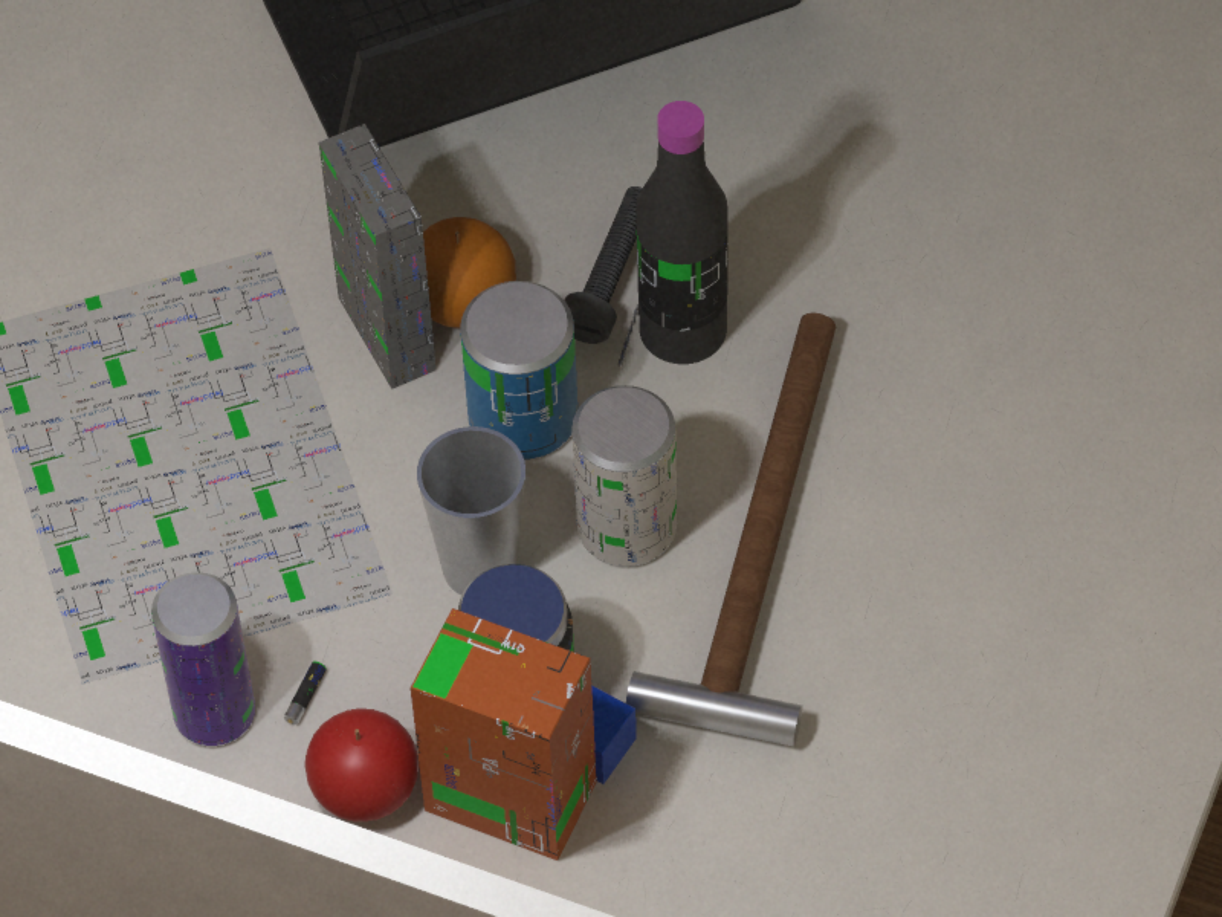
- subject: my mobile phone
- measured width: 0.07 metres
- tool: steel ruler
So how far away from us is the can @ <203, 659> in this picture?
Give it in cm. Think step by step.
True size ~ 5.2 cm
Edges: (162, 667), (244, 651)
Size in pixels = sqrt((244 - 162)**2 + (667 - 651)**2) = 84 px
Focal length ~ 4250 px
Depth = focal length * true size / size in pixels = 4250 * 5.2 / 84 = 263.1 cm
